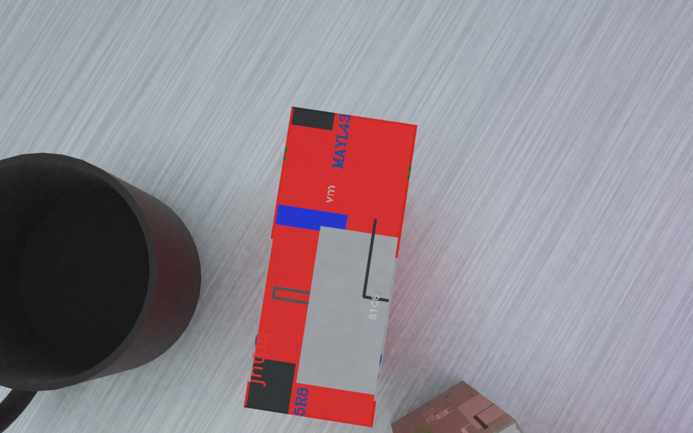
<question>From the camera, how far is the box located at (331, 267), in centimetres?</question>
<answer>Approximately 30.7cm</answer>
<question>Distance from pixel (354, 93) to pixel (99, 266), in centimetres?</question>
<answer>Approximately 14.6cm</answer>
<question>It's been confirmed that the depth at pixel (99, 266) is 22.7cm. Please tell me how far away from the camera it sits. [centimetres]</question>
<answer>22.7cm</answer>
